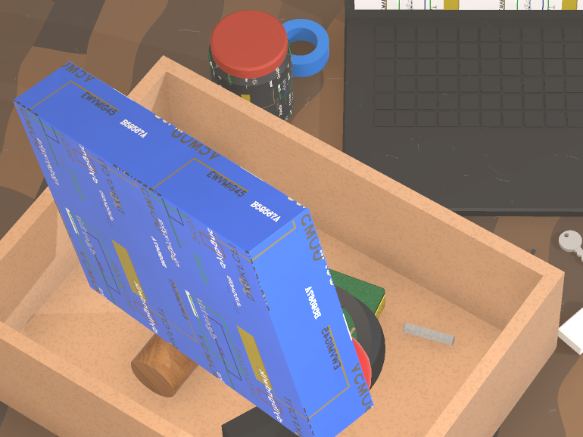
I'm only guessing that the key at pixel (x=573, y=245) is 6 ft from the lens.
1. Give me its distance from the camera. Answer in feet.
roughly 7.3 ft
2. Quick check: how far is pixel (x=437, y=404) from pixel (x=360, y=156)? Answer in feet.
roughly 0.8 ft
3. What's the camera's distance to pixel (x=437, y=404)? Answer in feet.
roughly 7.1 ft
